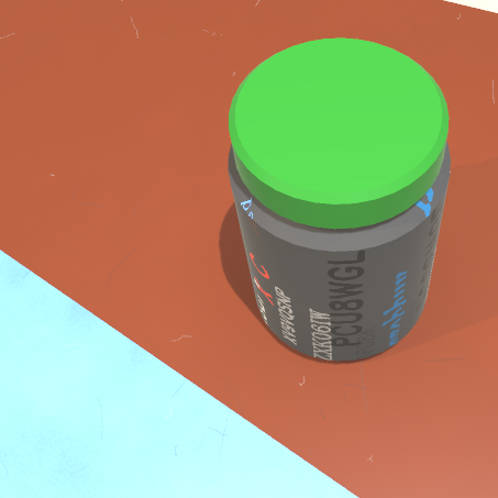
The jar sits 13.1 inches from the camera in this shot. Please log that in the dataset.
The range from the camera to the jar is 13.1 inches.
